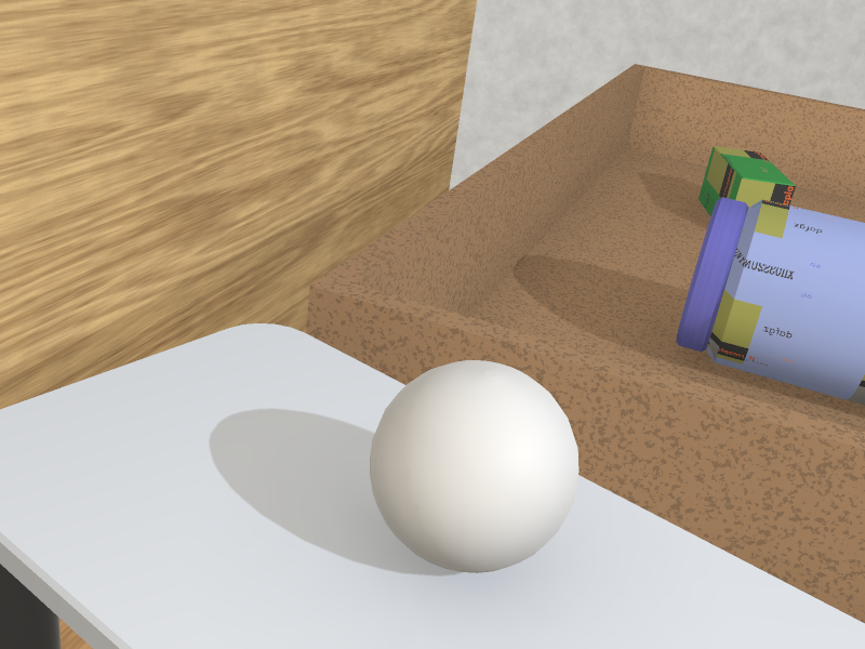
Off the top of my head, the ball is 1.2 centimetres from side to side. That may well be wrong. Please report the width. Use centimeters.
4.1 cm.
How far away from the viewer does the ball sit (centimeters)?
16.7 cm.
